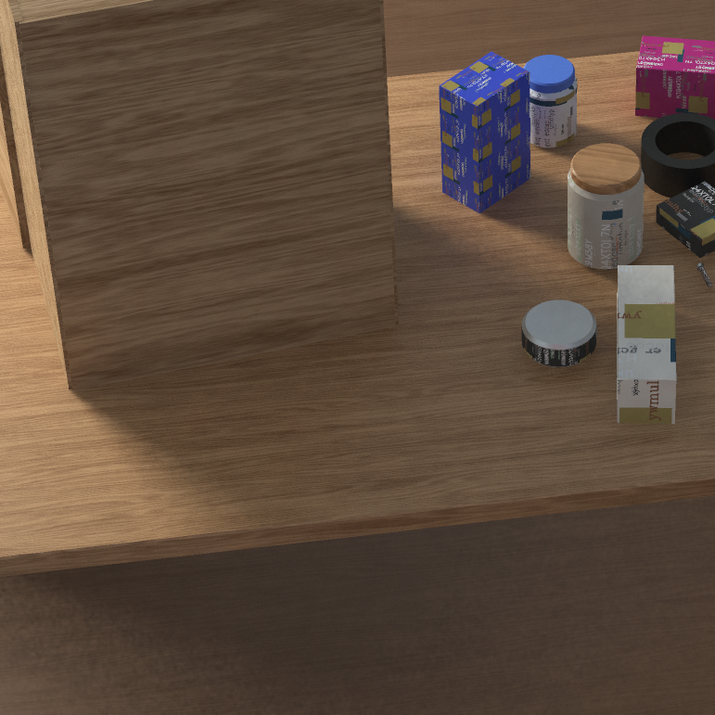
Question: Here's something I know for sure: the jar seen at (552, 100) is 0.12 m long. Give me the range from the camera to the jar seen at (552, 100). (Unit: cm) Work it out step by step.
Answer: True size: about 12.0 cm (from the question)
Endpoints: (548, 54), (556, 147)
Size in the image = sqrt((556 - 548)^2 + (147 - 54)^2) = 93 px
Focal length: about 3010 px
Depth = focal length * true size / size in the image = 3010 * 12.0 / 93 = 388.4 cm
